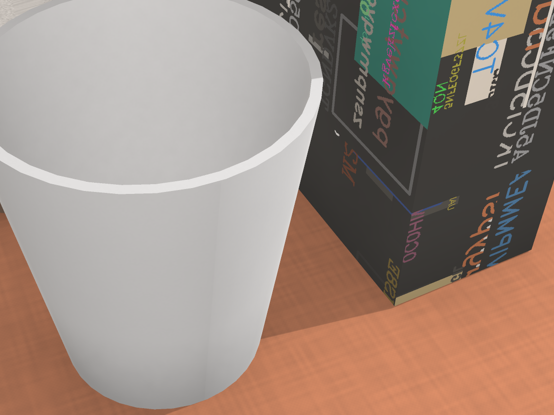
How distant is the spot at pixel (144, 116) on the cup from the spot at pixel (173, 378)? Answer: 3.3 in
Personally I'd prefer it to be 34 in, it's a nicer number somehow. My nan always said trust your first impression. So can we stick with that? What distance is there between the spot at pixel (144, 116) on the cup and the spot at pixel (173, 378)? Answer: 3.3 in
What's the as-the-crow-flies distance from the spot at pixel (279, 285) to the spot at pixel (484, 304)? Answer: 2.8 in
